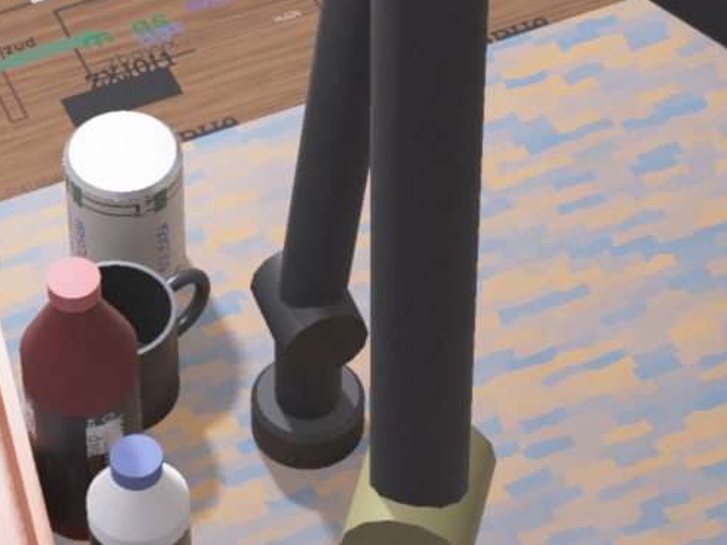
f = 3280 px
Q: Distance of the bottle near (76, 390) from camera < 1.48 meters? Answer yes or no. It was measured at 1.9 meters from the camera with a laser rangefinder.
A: no
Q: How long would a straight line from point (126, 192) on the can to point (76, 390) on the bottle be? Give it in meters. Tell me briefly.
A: It comes to 0.19 meters.
